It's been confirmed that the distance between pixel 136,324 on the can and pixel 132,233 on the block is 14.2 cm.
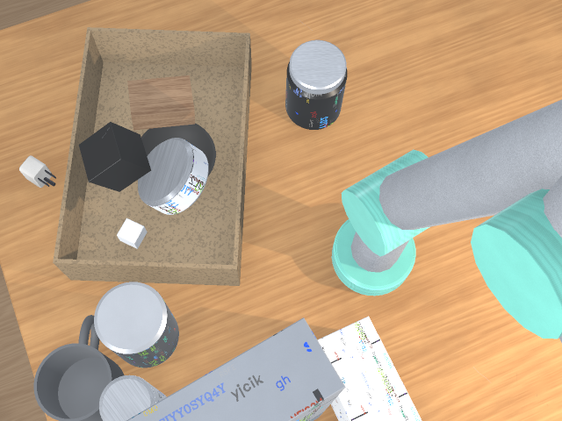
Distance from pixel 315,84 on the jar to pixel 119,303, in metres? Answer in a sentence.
The 3D distance between pixel 315,84 on the jar and pixel 119,303 comes to 0.307 m.
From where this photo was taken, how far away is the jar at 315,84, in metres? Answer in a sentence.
The jar at 315,84 is at a depth of 0.774 m.
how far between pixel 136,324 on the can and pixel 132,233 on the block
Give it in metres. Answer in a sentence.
A string stretched from pixel 136,324 on the can to pixel 132,233 on the block would measure 0.142 m.
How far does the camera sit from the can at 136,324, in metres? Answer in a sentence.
The can at 136,324 is at a depth of 0.679 m.
